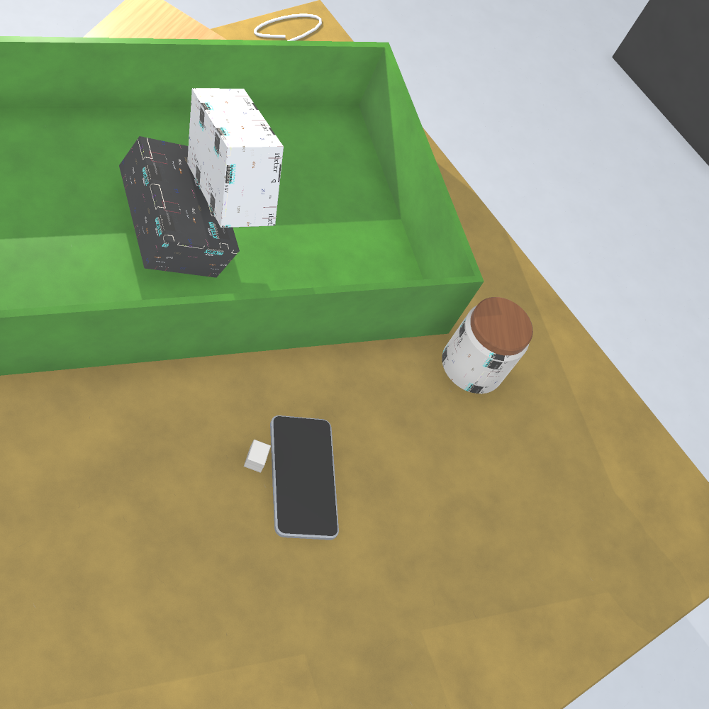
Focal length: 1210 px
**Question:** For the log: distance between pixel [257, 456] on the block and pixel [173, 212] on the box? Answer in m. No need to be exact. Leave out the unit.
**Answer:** 0.3

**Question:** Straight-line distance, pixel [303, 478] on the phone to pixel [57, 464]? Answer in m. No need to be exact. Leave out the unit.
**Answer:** 0.3

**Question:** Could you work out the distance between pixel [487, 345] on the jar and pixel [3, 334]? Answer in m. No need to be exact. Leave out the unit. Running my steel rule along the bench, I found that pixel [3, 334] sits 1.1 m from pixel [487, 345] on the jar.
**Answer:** 1.1

